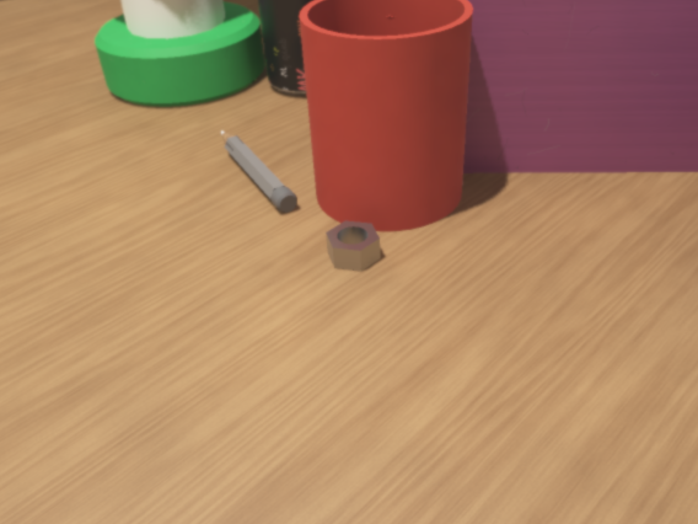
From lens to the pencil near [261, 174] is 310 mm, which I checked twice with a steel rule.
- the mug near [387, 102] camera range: 249 mm
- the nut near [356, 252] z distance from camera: 257 mm
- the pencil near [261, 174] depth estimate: 310 mm
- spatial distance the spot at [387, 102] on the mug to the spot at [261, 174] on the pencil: 84 mm
